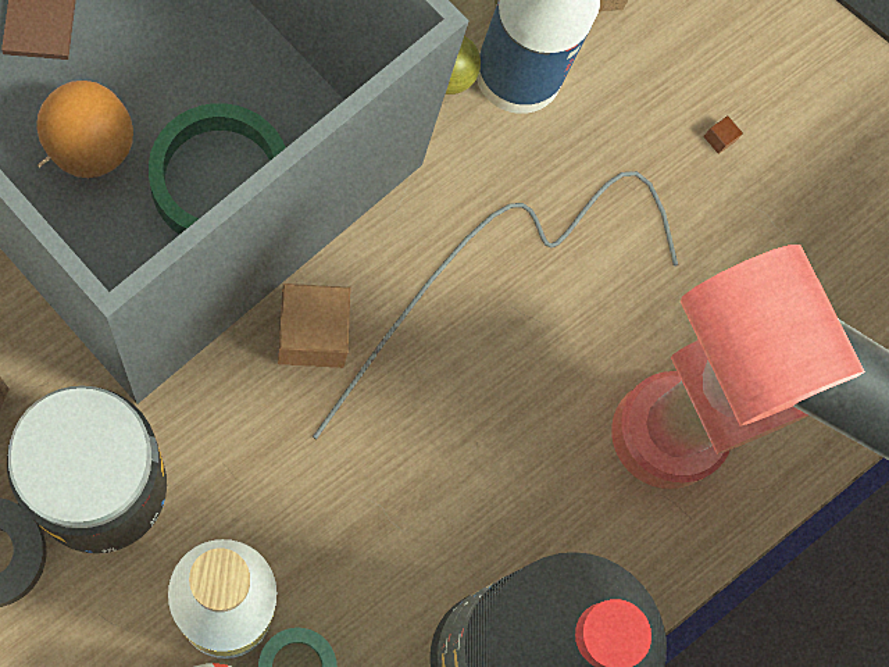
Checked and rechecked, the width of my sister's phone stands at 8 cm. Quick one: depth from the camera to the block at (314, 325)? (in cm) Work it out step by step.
Physical span ≈ 4.3 cm
Opposite edges: (281, 323), (348, 327)
Span in pixels = √((348 − 281)² + (327 − 323)²) = 67 px
Focal length ≈ 1450 px
Distance = focal length × physical span / span in pixels = 1450 × 4.3 / 67 = 93.1 cm
